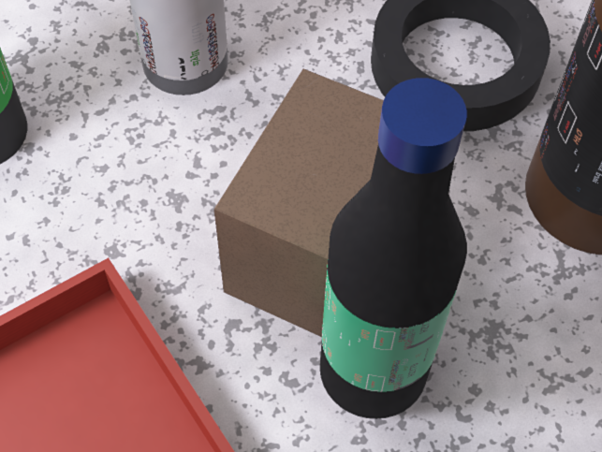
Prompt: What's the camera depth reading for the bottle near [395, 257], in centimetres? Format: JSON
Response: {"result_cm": 41.2}

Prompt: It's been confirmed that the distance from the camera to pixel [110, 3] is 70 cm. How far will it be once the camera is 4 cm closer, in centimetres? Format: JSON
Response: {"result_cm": 66}

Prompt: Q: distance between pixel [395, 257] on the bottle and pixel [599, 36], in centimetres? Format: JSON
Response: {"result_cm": 16.3}

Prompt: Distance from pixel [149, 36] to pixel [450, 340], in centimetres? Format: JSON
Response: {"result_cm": 25.6}

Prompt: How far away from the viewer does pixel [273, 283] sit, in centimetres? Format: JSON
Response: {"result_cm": 54.4}

